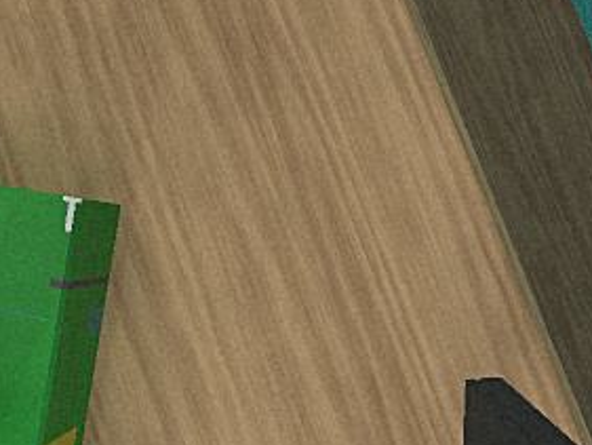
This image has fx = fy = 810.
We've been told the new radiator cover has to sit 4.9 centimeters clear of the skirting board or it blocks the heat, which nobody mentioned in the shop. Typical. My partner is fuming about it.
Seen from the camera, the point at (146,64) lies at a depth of 16.1 centimeters.
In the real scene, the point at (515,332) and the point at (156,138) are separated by 7.7 centimeters, point to point.
